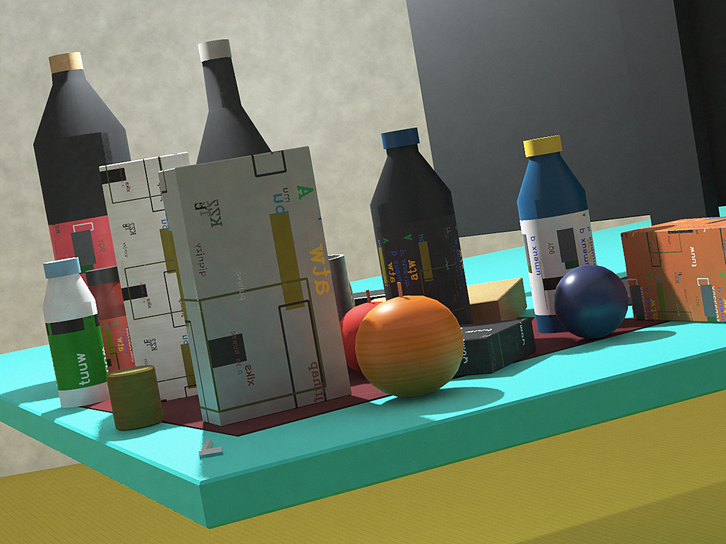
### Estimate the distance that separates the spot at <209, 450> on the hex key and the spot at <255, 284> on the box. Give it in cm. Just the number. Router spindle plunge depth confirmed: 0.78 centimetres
15.1

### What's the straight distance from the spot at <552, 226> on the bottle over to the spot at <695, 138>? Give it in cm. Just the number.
19.1

